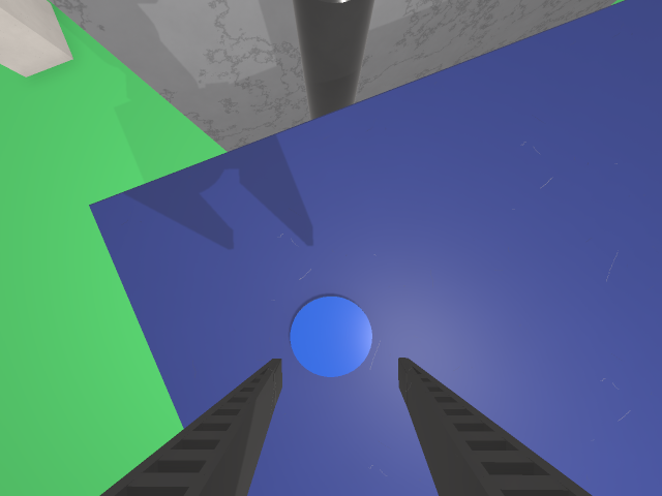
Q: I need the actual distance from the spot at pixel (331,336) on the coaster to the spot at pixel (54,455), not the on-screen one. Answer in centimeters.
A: 154.7 centimeters
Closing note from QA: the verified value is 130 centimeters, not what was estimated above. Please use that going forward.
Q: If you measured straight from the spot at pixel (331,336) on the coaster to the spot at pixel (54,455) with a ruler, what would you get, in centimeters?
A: 130 centimeters
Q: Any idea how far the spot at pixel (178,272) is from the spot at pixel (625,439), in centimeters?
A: 43 centimeters
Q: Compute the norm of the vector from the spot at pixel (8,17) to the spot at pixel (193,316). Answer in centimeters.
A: 104.8 centimeters
